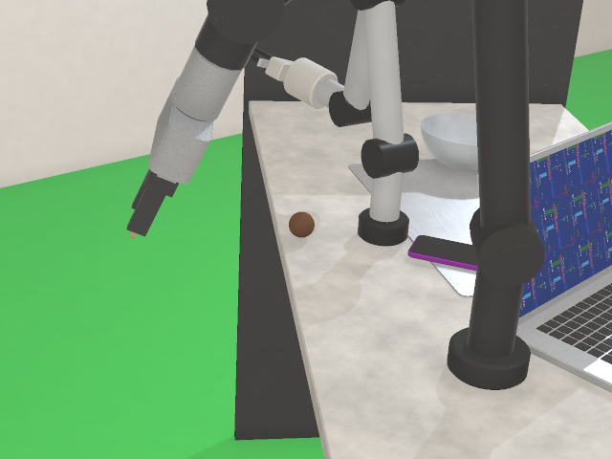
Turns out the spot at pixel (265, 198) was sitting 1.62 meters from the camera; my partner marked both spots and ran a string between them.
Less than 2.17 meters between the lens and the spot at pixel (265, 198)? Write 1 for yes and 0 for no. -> 1
